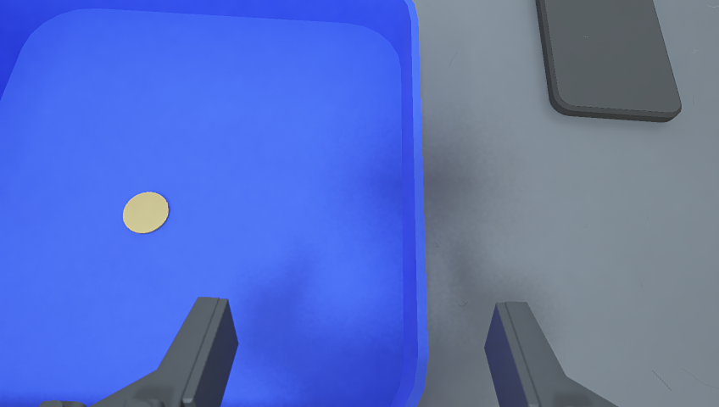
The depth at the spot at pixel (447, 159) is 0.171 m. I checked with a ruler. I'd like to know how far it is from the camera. 0.171 m
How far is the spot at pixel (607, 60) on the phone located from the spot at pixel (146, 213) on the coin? 0.194 m
